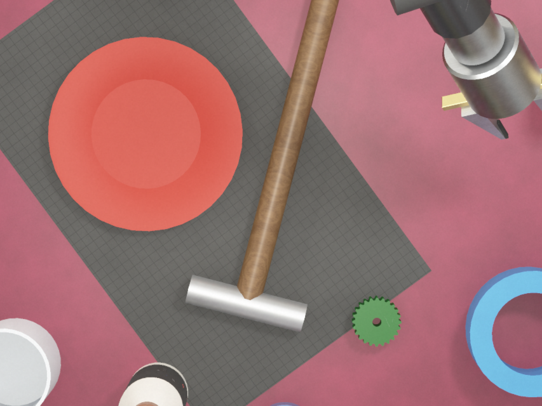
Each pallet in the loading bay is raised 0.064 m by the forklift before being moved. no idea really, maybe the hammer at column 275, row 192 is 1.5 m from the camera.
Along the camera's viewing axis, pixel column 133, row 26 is 2 m out.
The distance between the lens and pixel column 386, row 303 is 2 m.
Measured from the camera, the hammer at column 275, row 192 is 2 m away.
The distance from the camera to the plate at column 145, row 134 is 2 m.
